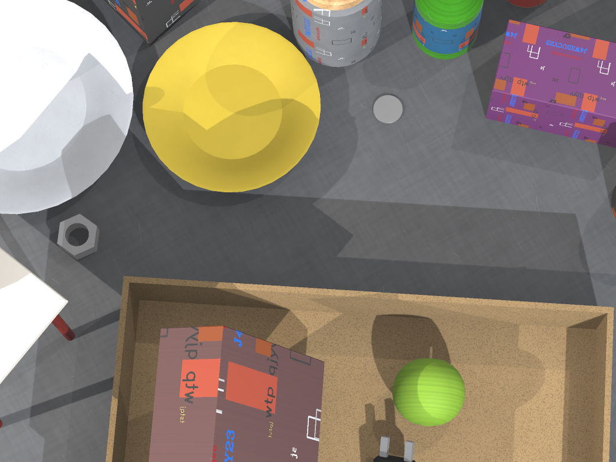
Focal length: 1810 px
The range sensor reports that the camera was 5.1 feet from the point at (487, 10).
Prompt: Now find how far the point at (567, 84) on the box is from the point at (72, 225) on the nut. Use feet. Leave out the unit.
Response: 1.4

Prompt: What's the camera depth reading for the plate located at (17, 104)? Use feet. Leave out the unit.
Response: 5.1

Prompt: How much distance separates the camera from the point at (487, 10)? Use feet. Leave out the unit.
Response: 5.1

